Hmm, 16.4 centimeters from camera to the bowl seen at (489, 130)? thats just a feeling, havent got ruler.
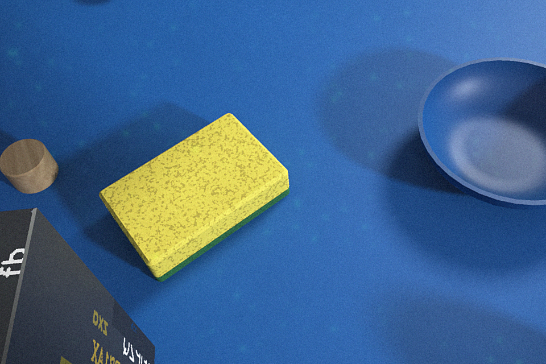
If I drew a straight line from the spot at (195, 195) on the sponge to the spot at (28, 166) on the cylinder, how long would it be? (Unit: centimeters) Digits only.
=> 11.9
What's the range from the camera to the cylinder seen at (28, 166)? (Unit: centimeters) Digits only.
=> 35.9
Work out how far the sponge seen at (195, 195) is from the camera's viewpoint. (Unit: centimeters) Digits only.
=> 33.2
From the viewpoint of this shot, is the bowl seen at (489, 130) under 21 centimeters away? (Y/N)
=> N.
